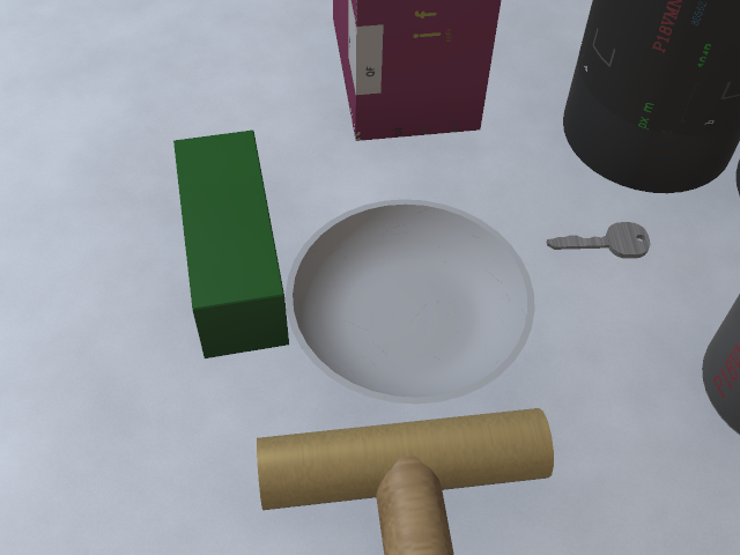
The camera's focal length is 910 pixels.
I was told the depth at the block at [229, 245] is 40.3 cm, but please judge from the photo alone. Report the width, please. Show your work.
Depth ≈ 37.8 cm
Opposite edges: (186, 249), (274, 238)
Apparent span = √((274 - 186)² + (249 - 238)²) = 89 px
Actual span = depth · apparent span / focal length = 37.8 · 89 / 910 = 3.7 cm
